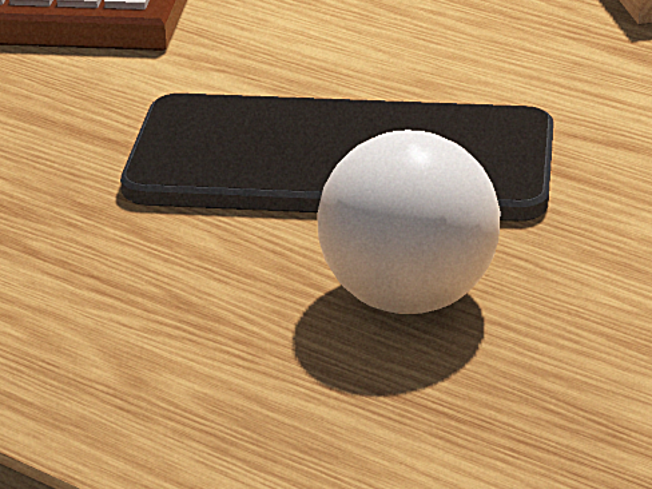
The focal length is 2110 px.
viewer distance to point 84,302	26.4 inches
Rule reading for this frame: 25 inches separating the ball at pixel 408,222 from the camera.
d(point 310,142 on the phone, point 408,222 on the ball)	4.9 inches
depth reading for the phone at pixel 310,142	29.6 inches
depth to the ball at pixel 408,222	25 inches
